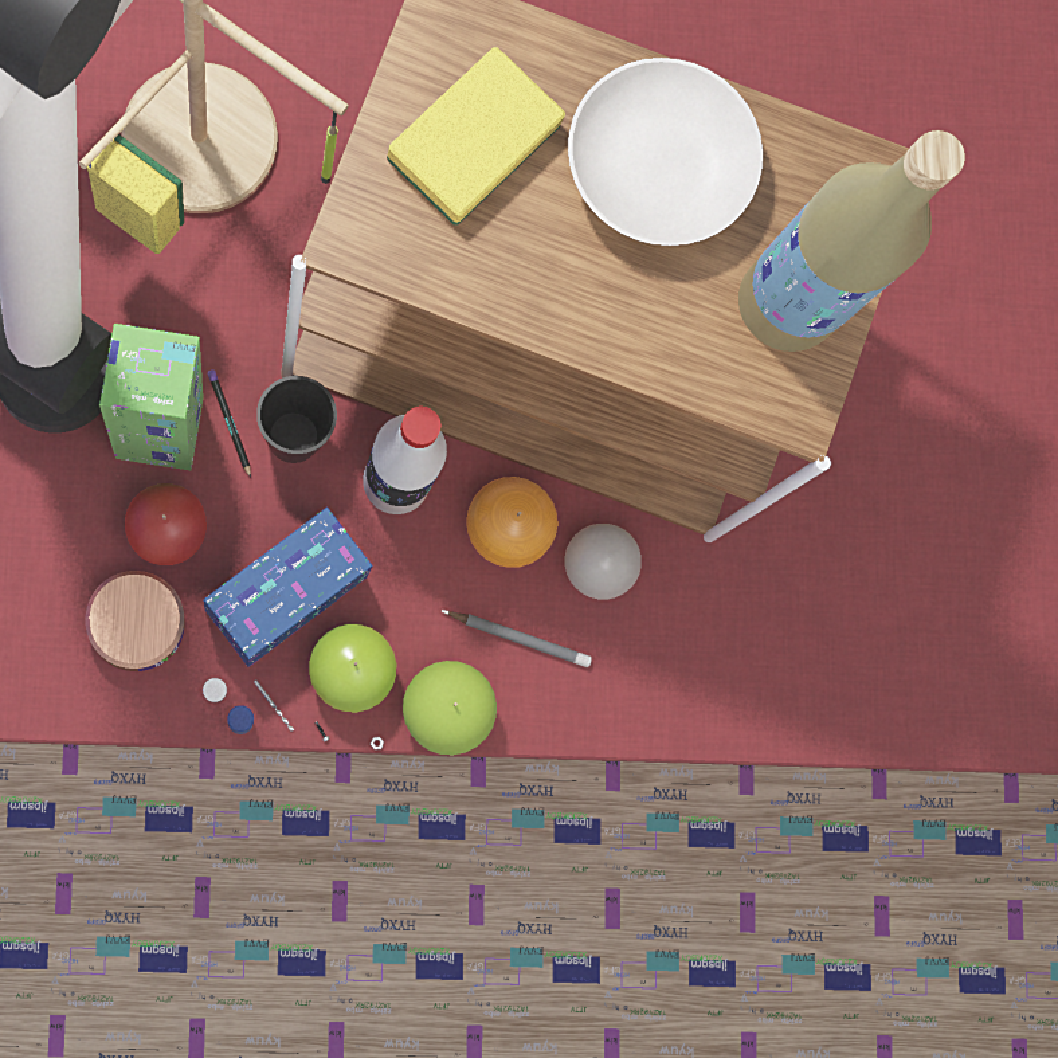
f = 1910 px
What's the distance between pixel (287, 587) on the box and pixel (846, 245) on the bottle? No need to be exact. approximately 59 centimeters
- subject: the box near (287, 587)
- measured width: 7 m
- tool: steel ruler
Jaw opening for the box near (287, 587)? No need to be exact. Roughly 7 centimeters. The 7 m figure must have the wrong number or unit.
